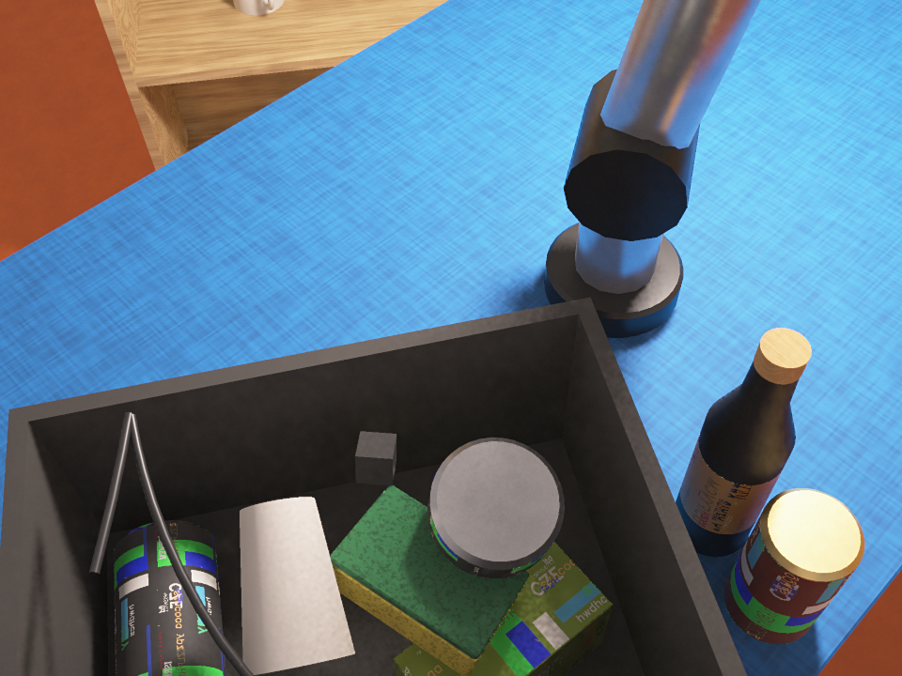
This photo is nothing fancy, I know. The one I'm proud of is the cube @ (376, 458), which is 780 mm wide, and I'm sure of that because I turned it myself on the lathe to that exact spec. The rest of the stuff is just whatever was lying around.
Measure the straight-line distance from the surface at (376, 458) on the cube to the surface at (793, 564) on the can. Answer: 274 mm
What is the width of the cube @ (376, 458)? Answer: That 780 mm doesn't fit this picture. I'd estimate 27 mm.
